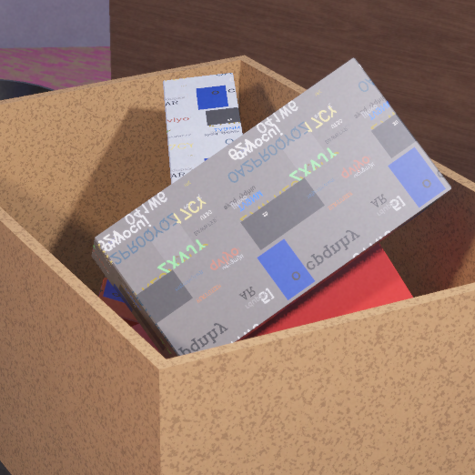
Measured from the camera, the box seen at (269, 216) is 92.9 centimetres away.
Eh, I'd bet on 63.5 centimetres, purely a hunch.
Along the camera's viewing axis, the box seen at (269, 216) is 92.9 centimetres out.
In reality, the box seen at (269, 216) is 8.9 centimetres wide.
